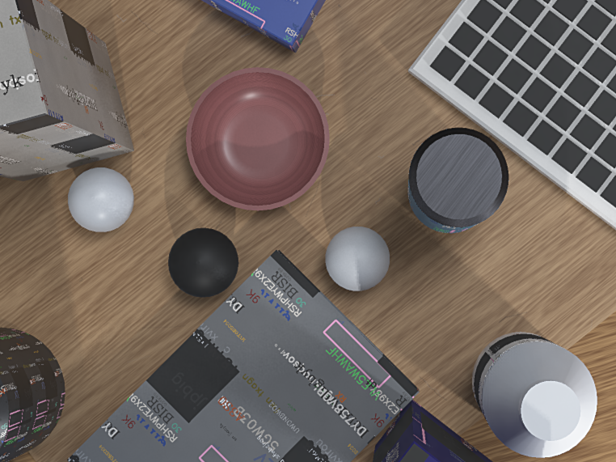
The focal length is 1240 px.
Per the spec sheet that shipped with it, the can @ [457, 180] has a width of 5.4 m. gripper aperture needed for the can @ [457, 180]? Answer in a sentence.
It looks closer to 5.4 cm, so I'd double-check that 5.4 m.
